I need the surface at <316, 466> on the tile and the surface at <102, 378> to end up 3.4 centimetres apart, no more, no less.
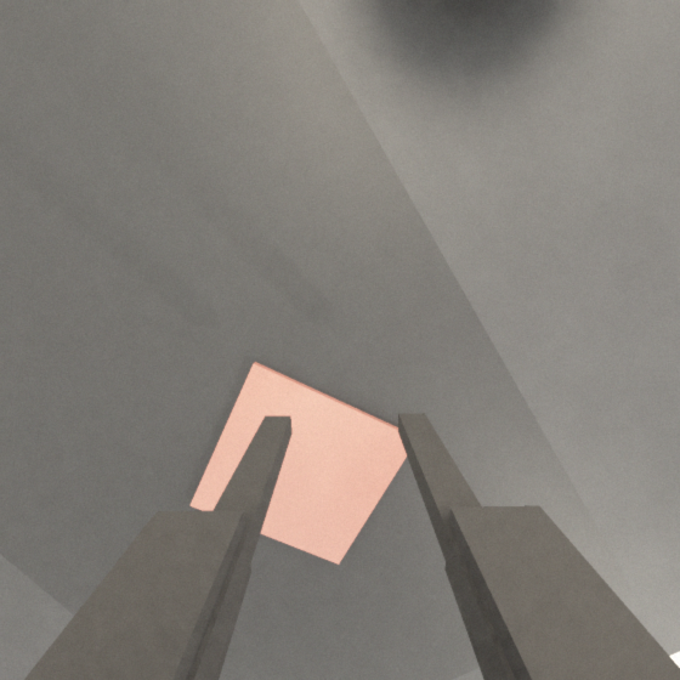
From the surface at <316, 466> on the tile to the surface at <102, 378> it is 13.5 centimetres.
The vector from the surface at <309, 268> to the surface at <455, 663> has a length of 31.3 centimetres.
